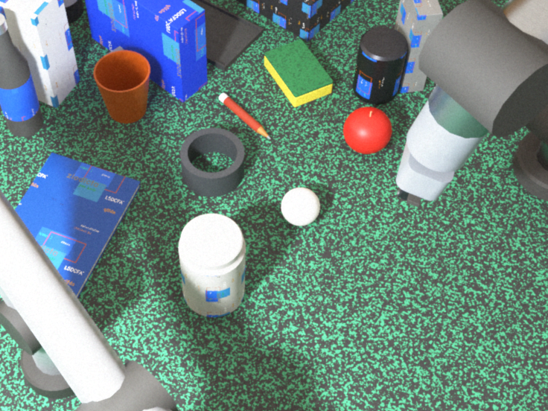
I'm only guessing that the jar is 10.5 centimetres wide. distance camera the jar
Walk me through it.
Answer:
True size ≈ 8.4 cm
Edges: (180, 265), (244, 265)
Size in pixels = 244 − 180 = 64 px
Focal length ≈ 870 px
Distance = focal length × true size ÷ size in pixels = 870 × 8.4 ÷ 64 = 114.2 cm
